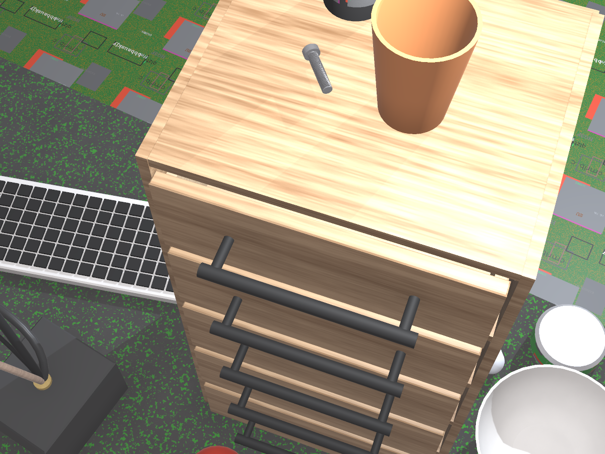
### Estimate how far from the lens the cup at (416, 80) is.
568 mm

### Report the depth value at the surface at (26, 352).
949 mm

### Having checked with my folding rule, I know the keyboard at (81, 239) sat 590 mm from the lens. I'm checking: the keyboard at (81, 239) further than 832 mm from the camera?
no

